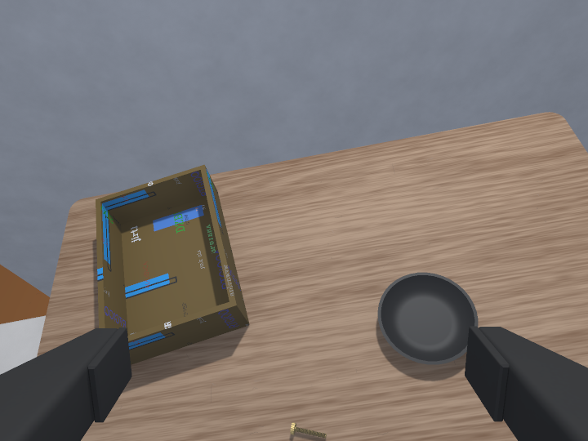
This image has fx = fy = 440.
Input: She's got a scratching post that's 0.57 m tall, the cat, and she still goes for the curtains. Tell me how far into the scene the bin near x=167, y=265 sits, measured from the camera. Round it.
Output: 0.5 m
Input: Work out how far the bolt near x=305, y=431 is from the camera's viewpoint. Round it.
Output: 0.38 m
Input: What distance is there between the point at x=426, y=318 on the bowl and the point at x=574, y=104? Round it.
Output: 0.65 m
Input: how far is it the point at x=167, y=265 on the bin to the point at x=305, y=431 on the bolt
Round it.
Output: 0.23 m
